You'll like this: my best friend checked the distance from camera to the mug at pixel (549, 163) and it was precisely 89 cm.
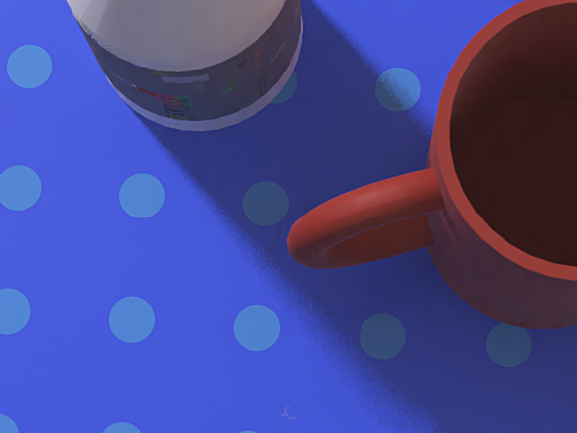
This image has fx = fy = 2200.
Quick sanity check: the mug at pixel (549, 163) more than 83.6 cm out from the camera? yes
